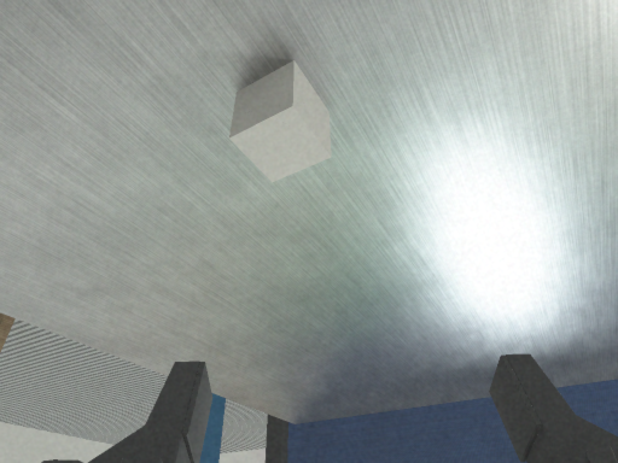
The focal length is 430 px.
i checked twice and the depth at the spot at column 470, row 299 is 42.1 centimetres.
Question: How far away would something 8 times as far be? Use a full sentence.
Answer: That would be 336.8 centimetres.

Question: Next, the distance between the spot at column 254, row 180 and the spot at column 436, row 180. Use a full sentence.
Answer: As the crow flies, the spot at column 254, row 180 to the spot at column 436, row 180 is 12.1 centimetres.

